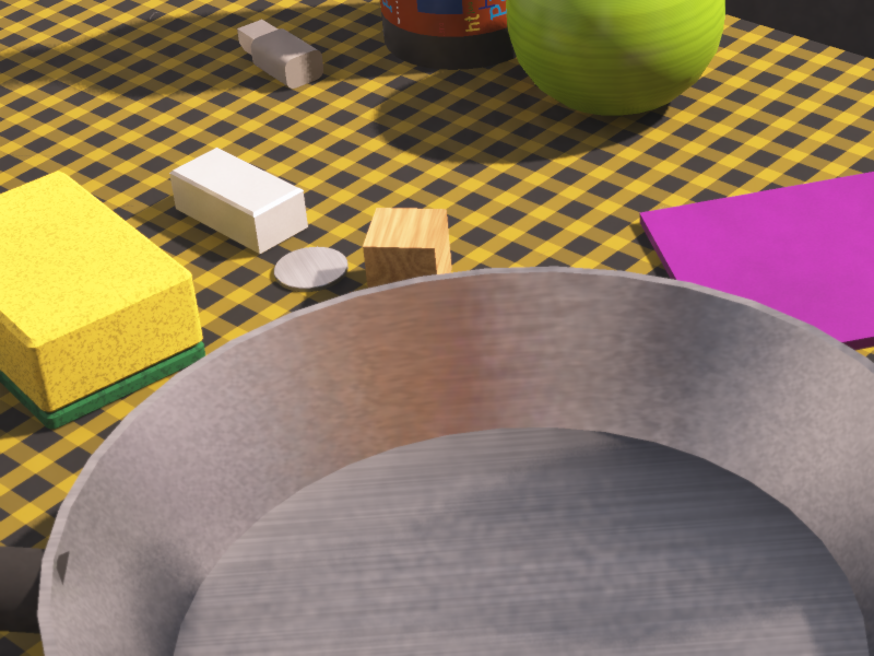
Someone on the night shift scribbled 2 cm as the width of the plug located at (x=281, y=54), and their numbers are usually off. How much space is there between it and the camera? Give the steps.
True size ≈ 1.9 cm
Edges: (267, 72), (290, 34)
Apparent size = √((290 − 267)² + (72 − 34)²) = 44 px
Focal length ≈ 1990 px
Depth = focal length × true size / apparent size = 1990 × 1.9 / 44 = 85.9 cm
